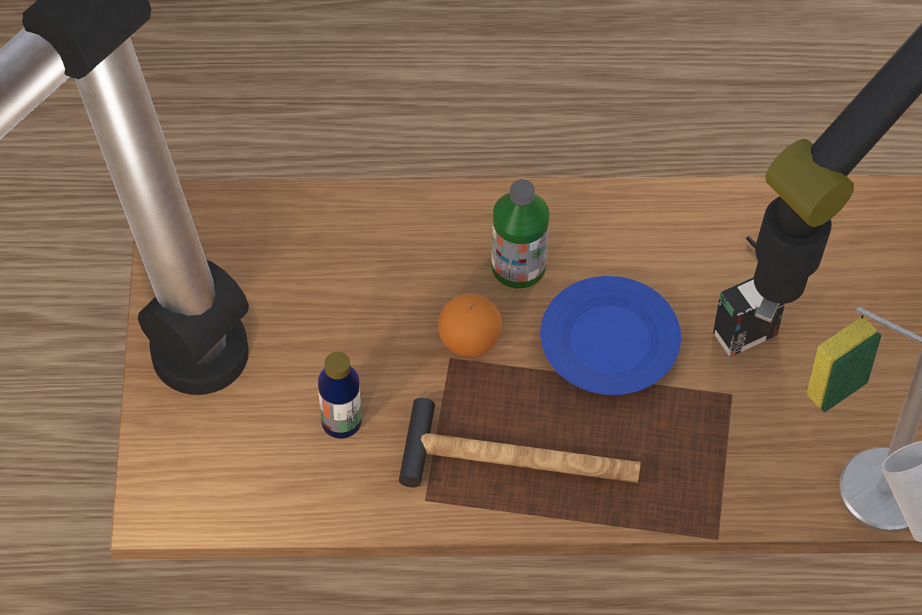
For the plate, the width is 0.6ft.
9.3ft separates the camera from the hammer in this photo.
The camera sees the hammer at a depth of 9.3ft.
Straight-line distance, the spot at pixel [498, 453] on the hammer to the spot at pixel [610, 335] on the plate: 0.8ft.
